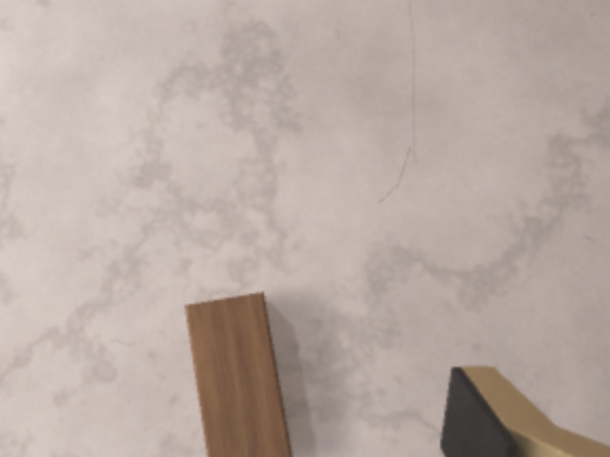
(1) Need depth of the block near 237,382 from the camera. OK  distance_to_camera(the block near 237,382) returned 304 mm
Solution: Depth: 304 mm.
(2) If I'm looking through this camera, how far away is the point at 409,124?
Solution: 363 mm from the camera.
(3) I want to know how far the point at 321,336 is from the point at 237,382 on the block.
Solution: 55 mm
